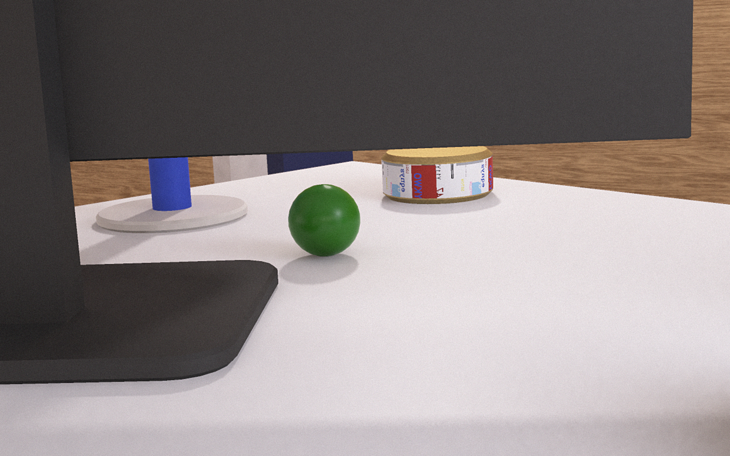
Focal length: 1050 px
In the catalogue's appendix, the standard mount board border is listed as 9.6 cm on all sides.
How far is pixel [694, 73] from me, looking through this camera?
312.6 cm

